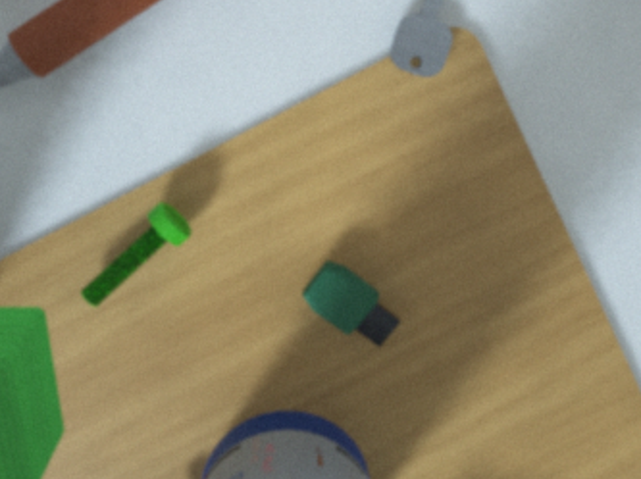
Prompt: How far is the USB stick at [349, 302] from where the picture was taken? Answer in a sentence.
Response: The camera sees the USB stick at [349, 302] at a depth of 258 mm.

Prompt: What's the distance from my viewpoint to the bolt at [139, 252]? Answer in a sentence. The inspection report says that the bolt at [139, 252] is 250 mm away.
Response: The bolt at [139, 252] has a depth from the camera of 250 mm.

